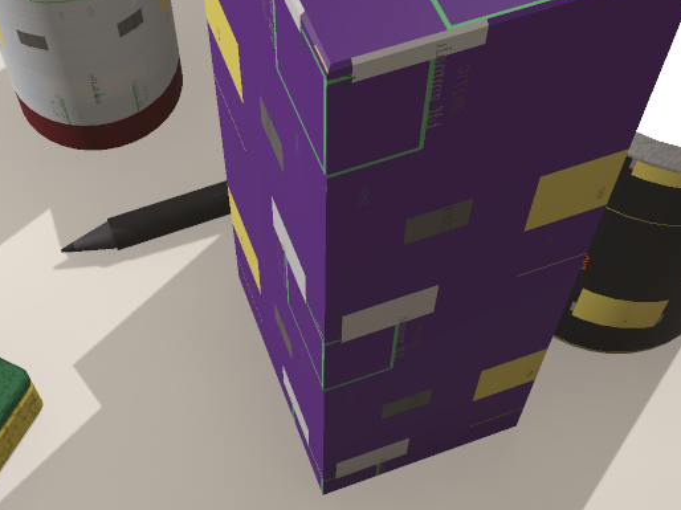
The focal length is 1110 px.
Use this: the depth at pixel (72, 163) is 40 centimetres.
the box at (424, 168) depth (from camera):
20.2 centimetres
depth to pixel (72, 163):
40 centimetres
